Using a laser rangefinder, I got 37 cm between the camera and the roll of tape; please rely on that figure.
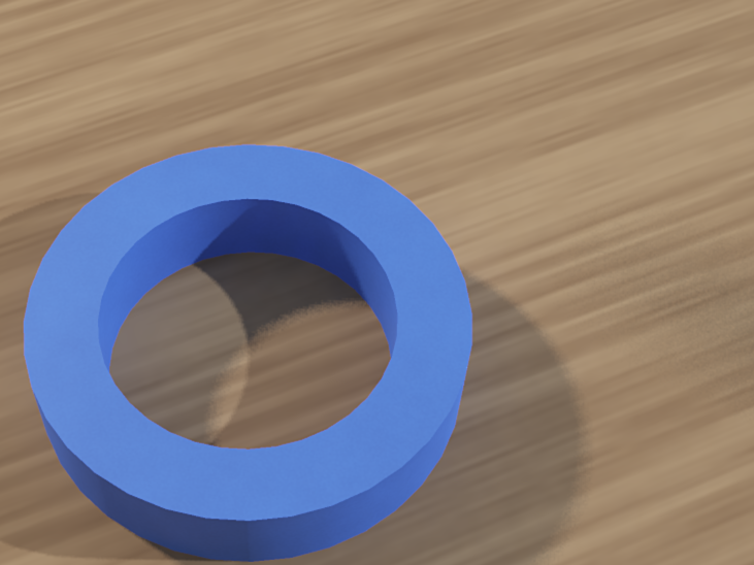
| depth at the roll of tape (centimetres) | 37 |
